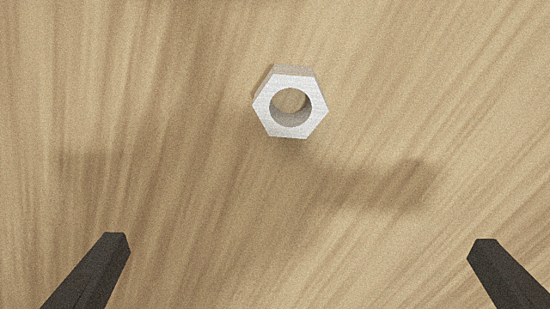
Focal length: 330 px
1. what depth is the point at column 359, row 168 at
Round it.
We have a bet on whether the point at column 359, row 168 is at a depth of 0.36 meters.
Roughly 0.15 meters
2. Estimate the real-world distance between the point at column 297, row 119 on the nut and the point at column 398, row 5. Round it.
Roughly 0.06 meters
